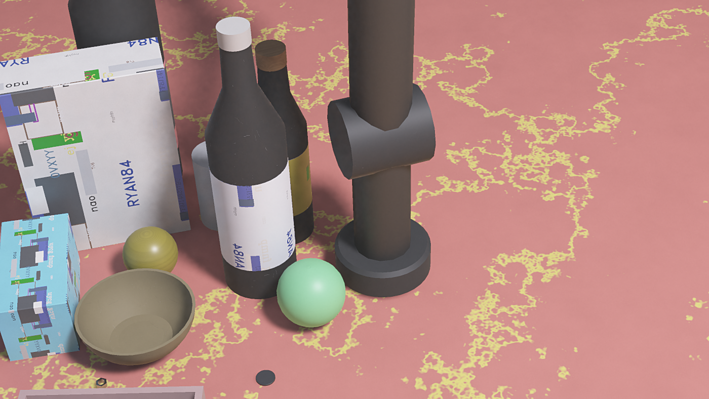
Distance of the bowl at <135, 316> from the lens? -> 1.144 m
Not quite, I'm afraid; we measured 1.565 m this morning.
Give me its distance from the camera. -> 1.565 m
